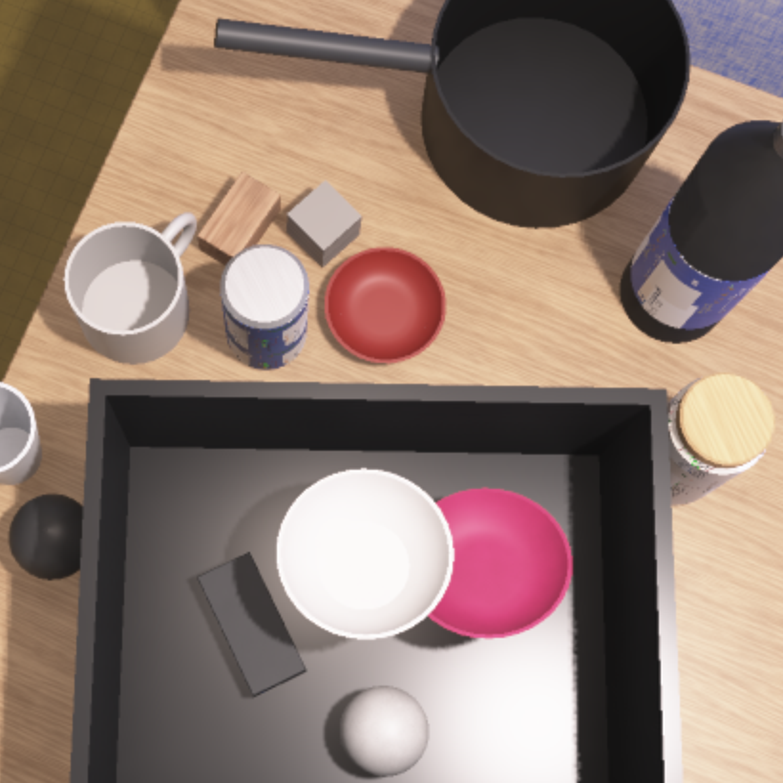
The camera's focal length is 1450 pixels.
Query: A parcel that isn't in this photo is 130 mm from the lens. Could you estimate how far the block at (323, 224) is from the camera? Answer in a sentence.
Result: The depth of the block at (323, 224) is 1164 mm.
